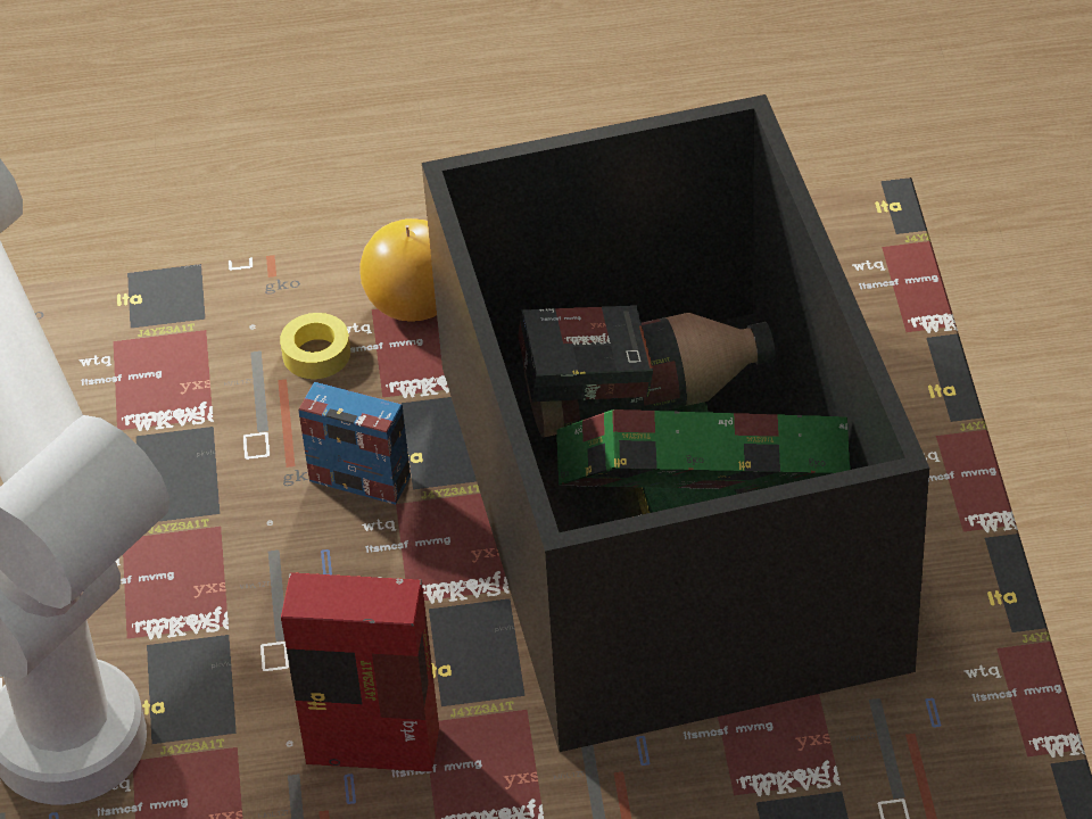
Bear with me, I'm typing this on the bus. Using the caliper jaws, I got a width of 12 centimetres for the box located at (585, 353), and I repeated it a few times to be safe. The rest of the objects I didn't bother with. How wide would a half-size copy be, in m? 0.06
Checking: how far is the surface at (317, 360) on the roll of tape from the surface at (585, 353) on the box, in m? 0.36
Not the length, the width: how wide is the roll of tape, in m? 0.07
